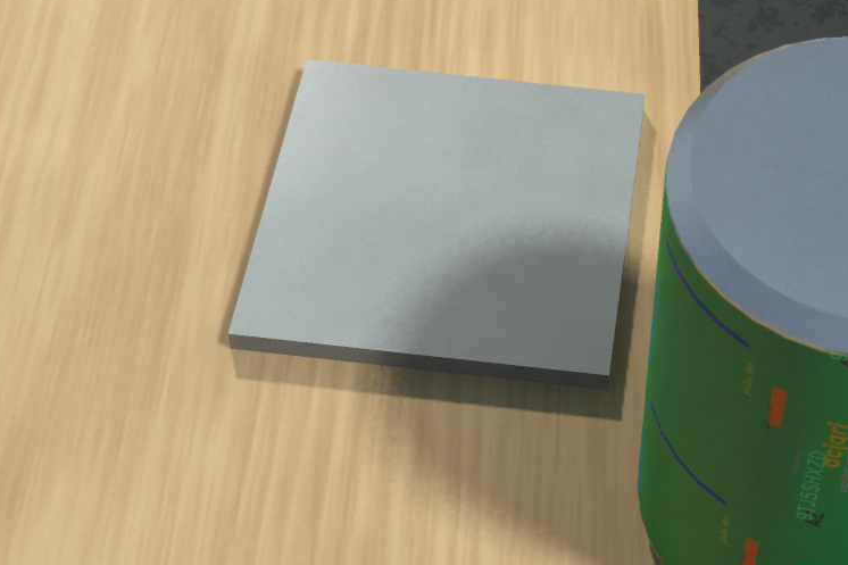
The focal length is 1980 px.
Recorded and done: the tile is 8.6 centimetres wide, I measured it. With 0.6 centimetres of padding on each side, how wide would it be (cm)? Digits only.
9.8
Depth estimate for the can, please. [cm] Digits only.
32.5
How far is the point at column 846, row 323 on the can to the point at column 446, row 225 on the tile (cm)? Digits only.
16.3
